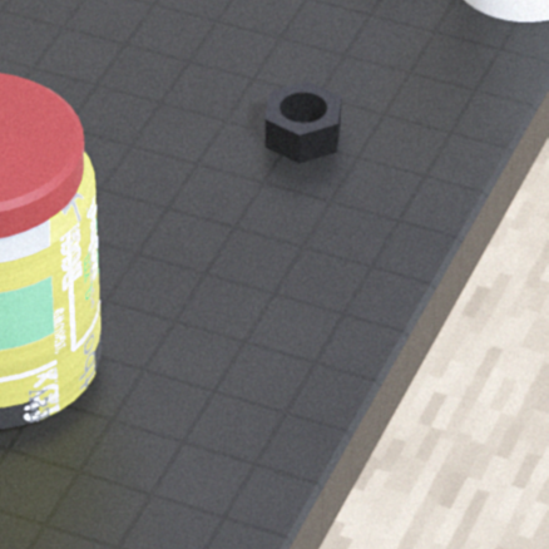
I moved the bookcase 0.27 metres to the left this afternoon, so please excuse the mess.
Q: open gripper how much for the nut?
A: roughly 0.03 metres
